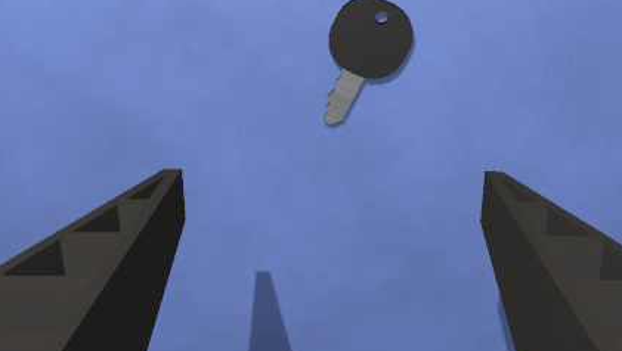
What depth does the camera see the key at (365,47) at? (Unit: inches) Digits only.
8.4

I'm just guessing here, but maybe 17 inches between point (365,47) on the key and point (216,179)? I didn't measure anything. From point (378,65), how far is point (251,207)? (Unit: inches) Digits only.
2.5

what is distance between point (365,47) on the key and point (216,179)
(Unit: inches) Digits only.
2.6

